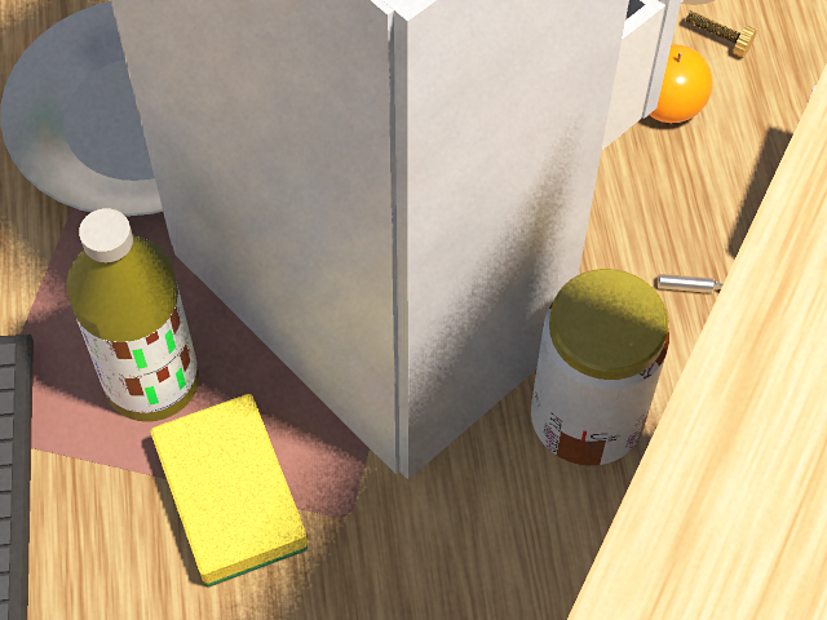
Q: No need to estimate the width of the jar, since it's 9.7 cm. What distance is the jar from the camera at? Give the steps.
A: Real size = 9.7 cm, as given
Edge pixels: (539, 352), (657, 381)
Size in the image = sqrt((657 - 539)^2 + (381 - 352)^2) = 122 px
Focal length: about 1600 px
Depth = focal length * real size / size in the image = 1600 * 9.7 / 122 = 127.2 cm
